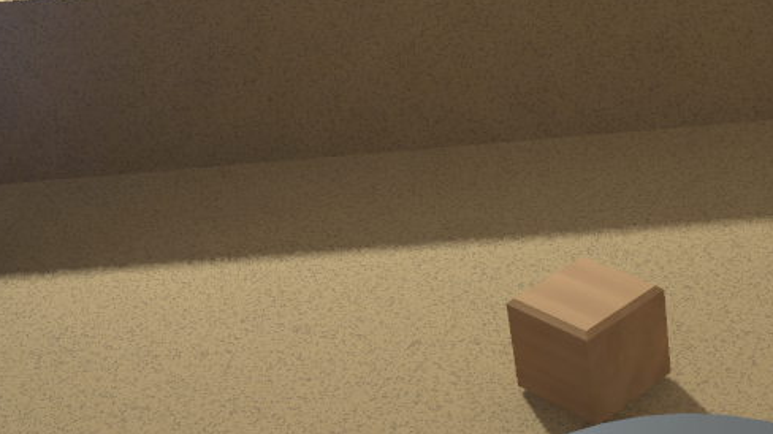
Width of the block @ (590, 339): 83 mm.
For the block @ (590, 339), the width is 83 mm.
